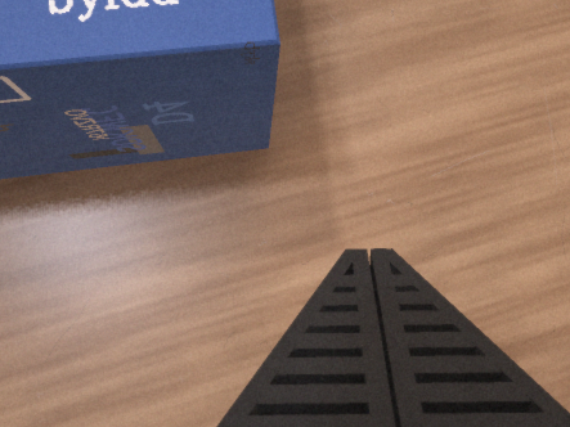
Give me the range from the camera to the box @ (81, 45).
12.3cm
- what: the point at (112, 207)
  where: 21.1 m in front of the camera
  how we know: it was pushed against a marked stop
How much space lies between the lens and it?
About 21.1cm, going by the photo. Is 21.1 m a typo?
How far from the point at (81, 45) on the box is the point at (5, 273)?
11.6cm
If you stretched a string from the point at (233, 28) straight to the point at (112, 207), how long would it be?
10.8cm
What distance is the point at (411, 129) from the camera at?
22.2cm
